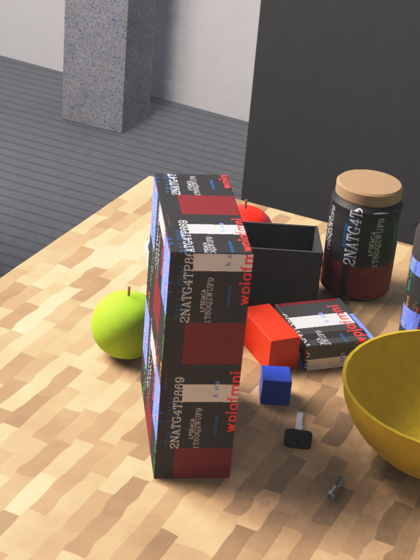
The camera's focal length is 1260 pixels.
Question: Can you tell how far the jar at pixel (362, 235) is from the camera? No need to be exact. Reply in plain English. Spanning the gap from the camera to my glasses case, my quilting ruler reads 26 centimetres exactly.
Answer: Looks like 131 centimetres.

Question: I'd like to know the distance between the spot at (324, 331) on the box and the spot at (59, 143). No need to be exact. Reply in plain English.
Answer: It's about 260 centimetres.

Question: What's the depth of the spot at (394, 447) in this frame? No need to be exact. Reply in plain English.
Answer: The spot at (394, 447) sits about 102 centimetres away.

